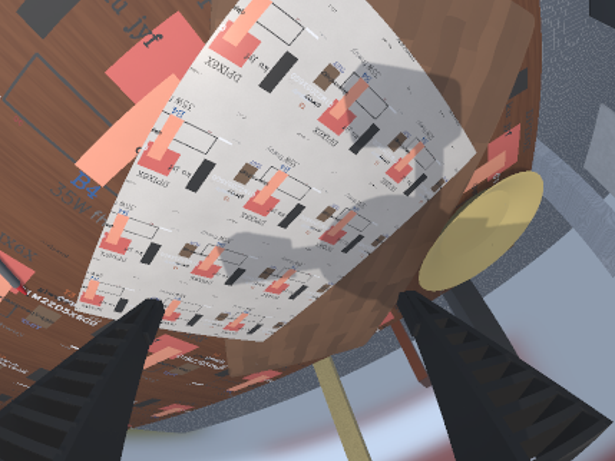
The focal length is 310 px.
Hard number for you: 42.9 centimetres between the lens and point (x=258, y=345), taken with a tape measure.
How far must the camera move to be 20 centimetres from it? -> 22.9 centimetres.
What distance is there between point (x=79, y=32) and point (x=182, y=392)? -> Around 58.4 centimetres.
